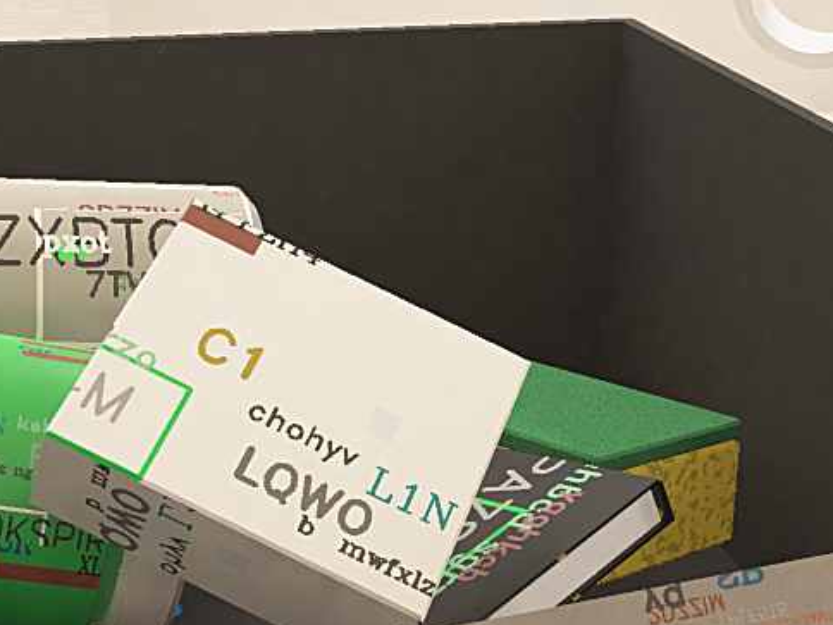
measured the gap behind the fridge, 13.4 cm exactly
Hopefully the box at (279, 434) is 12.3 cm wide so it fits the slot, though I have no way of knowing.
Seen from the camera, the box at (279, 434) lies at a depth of 34.7 cm.
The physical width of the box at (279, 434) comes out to 8.3 cm.
